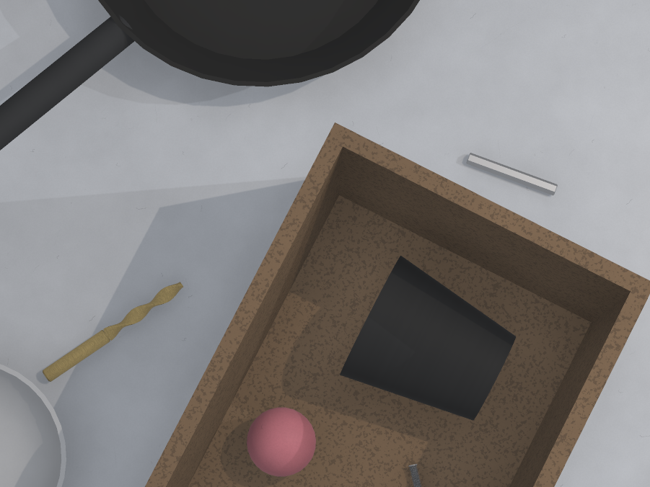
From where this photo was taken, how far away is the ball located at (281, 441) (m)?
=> Roughly 1.28 m
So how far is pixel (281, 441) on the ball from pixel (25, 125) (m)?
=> Roughly 0.25 m
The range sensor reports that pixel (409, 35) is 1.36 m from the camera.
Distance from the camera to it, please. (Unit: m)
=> 1.36 m
